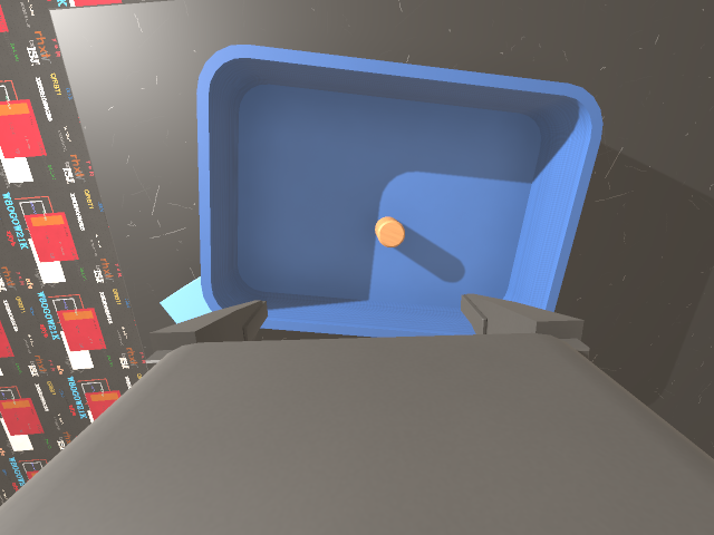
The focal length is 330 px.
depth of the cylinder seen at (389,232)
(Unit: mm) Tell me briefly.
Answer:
Close to 255 mm.
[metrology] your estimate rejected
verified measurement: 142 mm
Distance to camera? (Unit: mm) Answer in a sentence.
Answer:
It's 142 mm, as stated.
